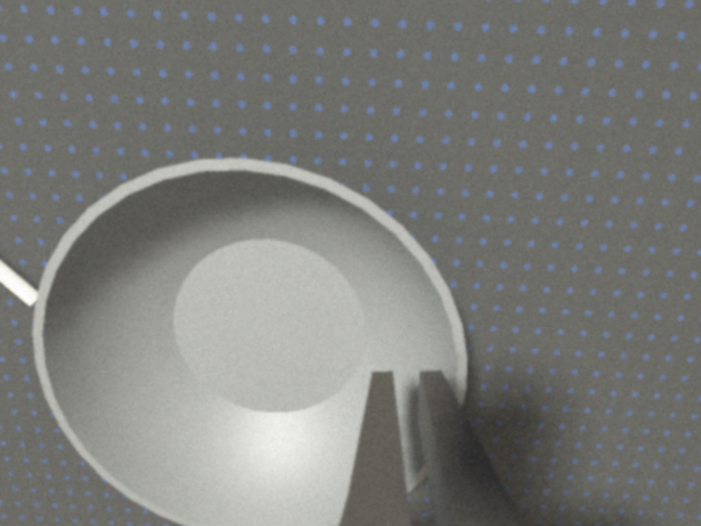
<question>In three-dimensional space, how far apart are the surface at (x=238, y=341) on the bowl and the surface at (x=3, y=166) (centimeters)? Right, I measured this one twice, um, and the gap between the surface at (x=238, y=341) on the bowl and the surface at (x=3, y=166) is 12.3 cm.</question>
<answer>12.3 centimetres</answer>
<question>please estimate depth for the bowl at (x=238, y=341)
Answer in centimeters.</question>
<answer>It's 21.5 centimetres away.</answer>
